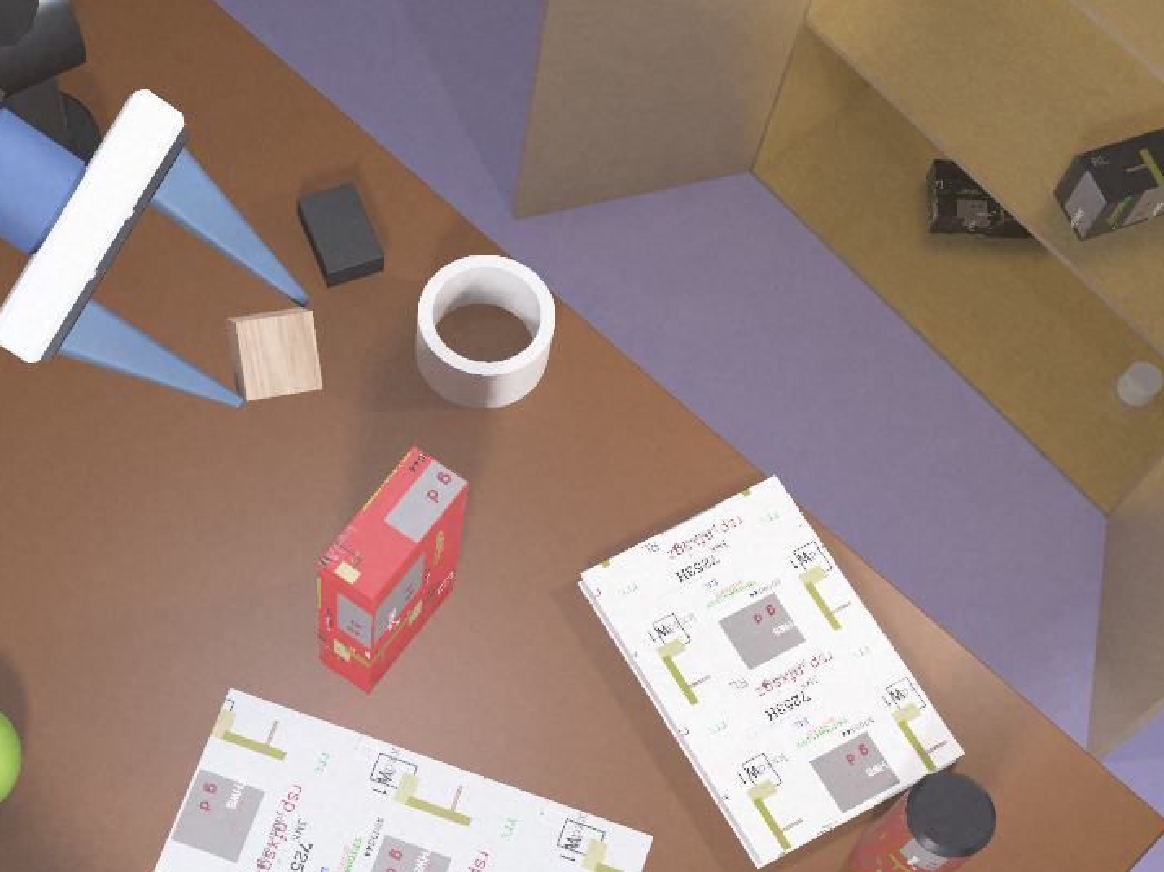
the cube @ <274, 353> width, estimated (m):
0.043
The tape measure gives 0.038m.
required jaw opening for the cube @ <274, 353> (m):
0.038
